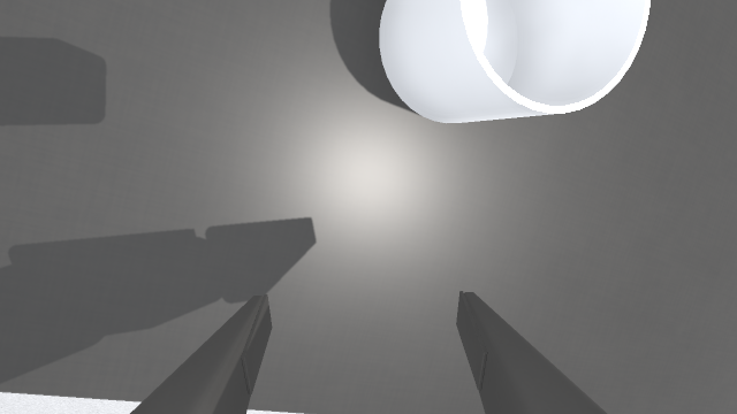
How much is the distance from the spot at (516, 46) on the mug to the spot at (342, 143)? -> The vector from the spot at (516, 46) on the mug to the spot at (342, 143) has a length of 12.4 cm.
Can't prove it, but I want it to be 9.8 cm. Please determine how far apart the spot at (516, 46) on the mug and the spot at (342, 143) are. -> The spot at (516, 46) on the mug and the spot at (342, 143) are 12.4 cm apart.
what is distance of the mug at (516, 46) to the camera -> The camera is separated from the mug at (516, 46) by 23.3 cm.
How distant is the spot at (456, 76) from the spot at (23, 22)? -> Going straight from the spot at (23, 22) to the spot at (456, 76) covers 18.5 cm.
